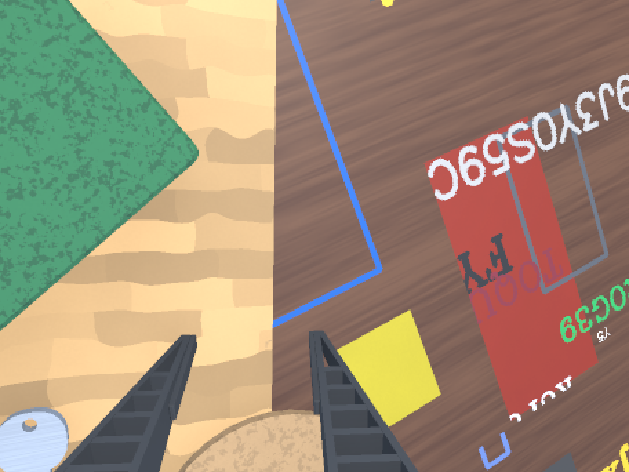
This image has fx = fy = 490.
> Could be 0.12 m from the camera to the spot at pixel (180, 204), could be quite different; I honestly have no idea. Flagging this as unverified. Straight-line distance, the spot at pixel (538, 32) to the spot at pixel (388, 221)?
~0.102 m
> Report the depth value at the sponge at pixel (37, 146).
Its depth is about 0.107 m.
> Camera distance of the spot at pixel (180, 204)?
Maybe 0.157 m.
